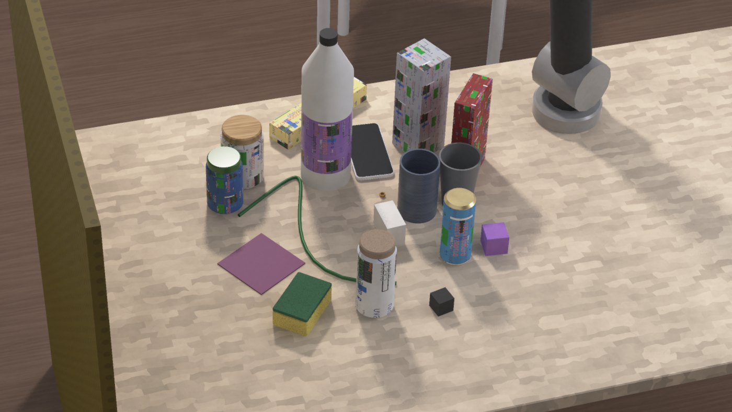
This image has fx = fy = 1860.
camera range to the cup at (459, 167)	322 cm.
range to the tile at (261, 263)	310 cm.
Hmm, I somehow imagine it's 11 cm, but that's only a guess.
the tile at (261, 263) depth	310 cm.
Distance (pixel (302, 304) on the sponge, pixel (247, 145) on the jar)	34 cm.
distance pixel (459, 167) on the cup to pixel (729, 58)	67 cm.
